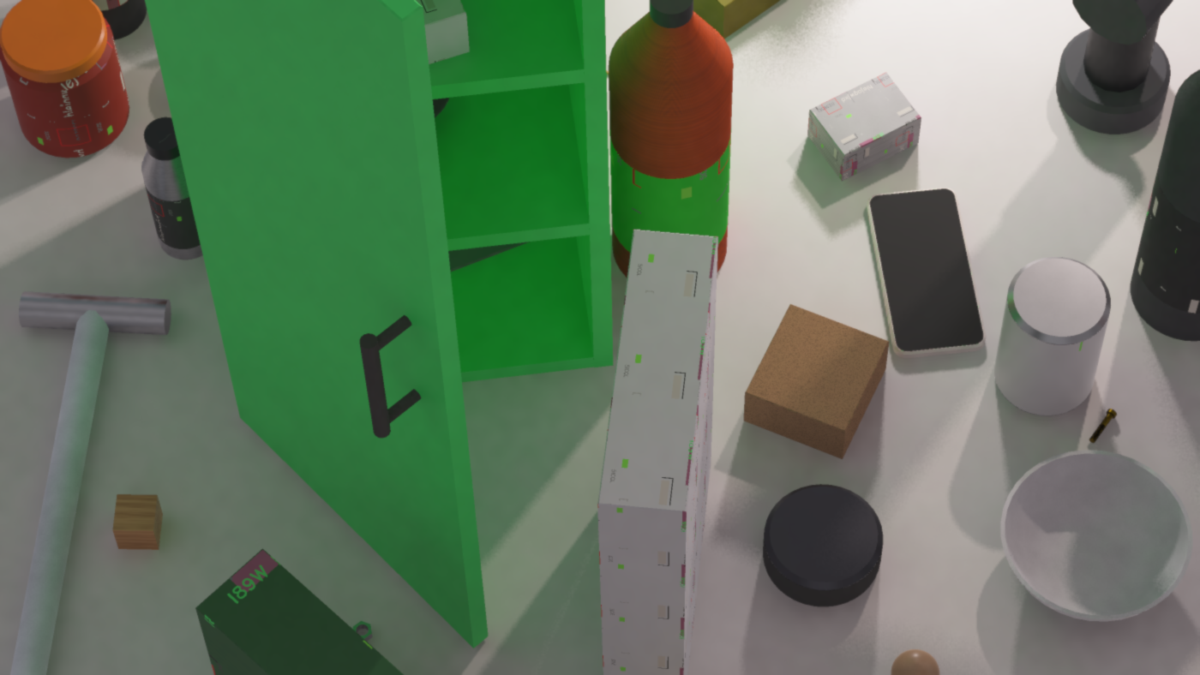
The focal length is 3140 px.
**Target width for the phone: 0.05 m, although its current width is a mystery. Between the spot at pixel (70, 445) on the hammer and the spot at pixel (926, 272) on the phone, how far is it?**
0.65 m

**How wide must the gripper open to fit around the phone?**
0.07 m

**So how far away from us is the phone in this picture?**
2.38 m

